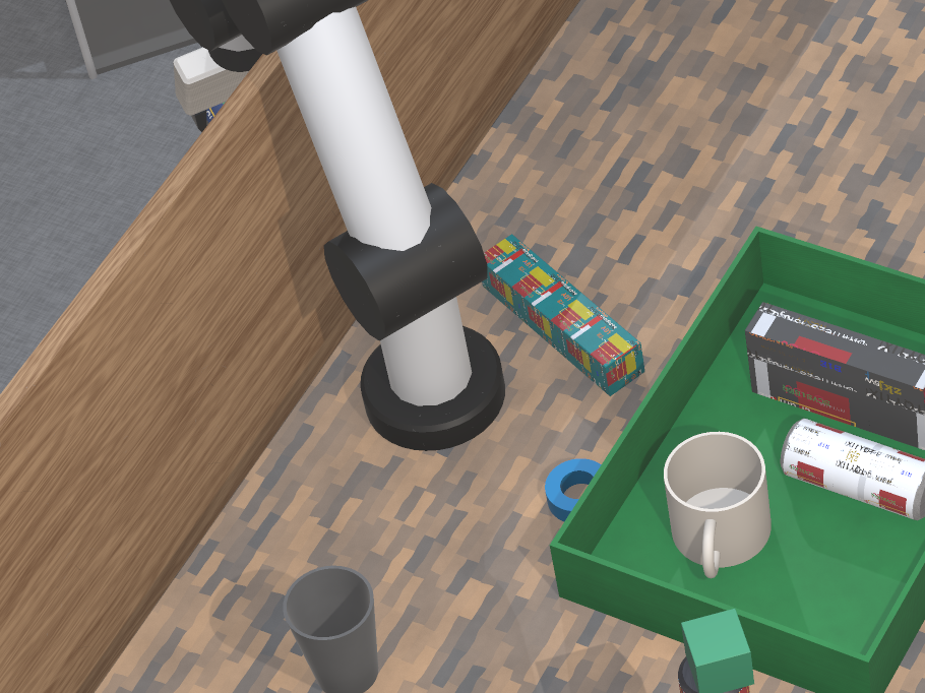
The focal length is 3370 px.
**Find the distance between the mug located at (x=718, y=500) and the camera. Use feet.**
9.8

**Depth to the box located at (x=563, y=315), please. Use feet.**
10.2

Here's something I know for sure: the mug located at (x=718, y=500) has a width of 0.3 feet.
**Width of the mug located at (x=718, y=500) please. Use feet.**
0.3

